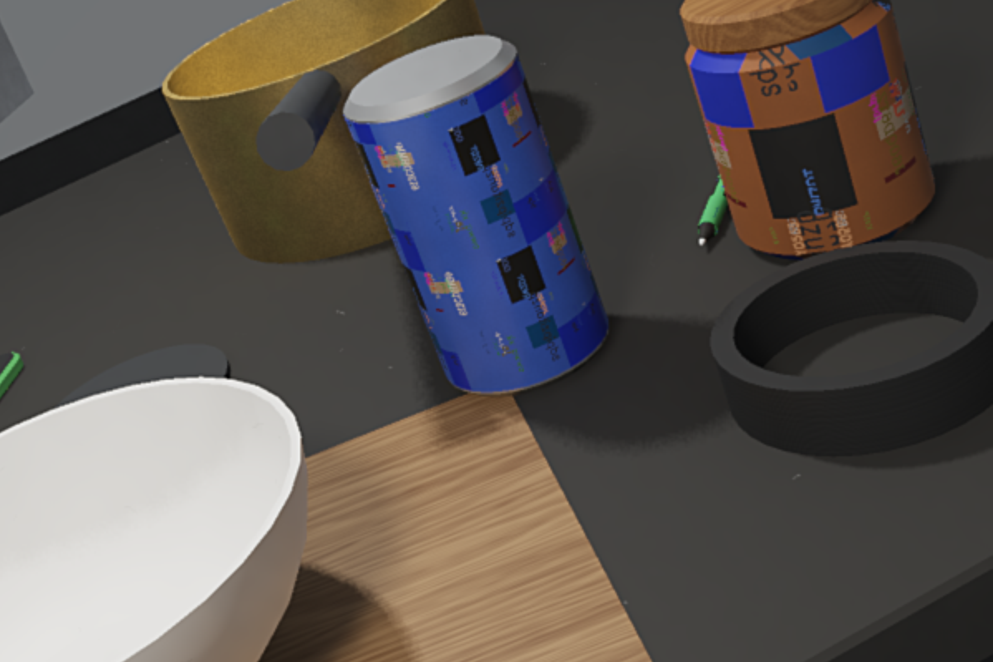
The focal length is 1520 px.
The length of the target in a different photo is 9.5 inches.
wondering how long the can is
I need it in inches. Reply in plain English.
5.2 inches.
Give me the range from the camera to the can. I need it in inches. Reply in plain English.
About 21 inches.
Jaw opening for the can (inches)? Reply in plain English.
2.5 inches
